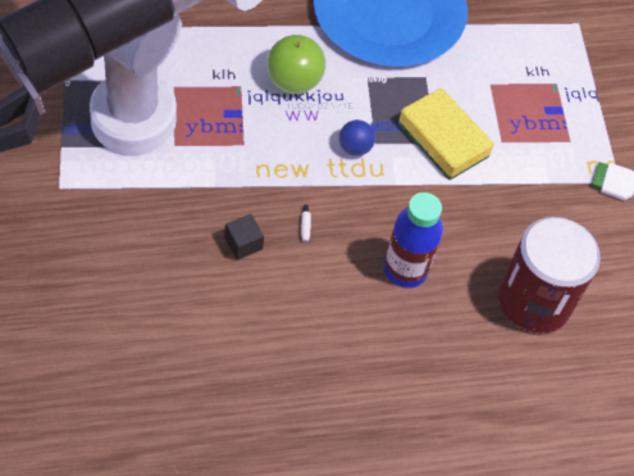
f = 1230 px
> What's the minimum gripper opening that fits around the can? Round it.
Something like 7 centimetres.
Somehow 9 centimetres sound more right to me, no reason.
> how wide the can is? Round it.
7 centimetres
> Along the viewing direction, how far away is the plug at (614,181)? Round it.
132 centimetres.
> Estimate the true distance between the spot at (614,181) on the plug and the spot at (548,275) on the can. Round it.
Approximately 23 centimetres.
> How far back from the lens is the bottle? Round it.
Looks like 119 centimetres.
